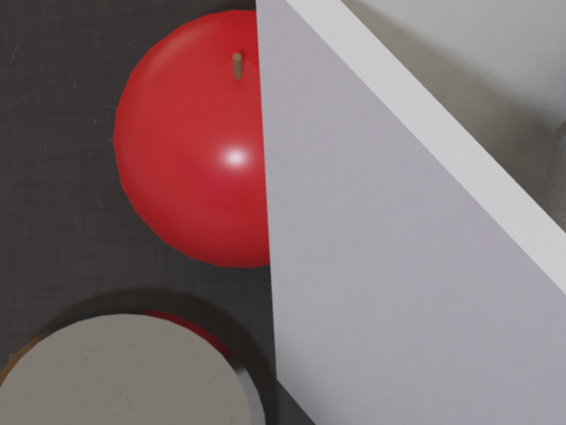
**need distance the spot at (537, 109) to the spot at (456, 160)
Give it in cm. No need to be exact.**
17

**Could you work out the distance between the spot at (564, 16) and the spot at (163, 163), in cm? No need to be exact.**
13

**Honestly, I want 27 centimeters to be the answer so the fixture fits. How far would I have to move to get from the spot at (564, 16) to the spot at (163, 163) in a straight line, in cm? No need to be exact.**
13

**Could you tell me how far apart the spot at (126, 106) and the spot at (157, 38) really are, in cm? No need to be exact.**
8

